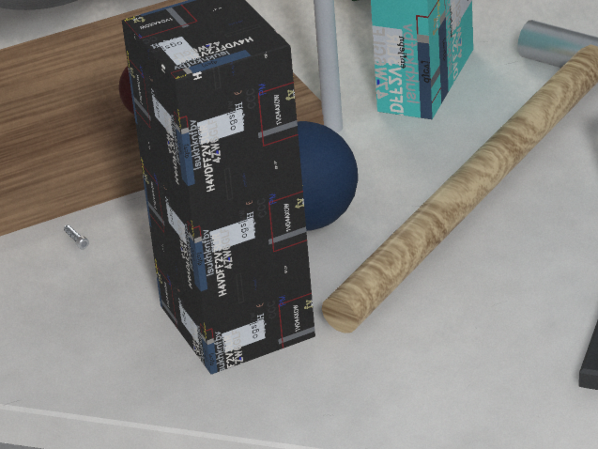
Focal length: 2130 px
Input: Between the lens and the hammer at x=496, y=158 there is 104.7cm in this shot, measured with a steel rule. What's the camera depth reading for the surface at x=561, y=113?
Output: About 108.9cm.
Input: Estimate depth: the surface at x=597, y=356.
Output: About 92.9cm.
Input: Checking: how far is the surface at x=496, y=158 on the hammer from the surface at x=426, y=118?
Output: About 7.6cm.
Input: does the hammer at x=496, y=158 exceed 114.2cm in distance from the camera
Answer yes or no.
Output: No.
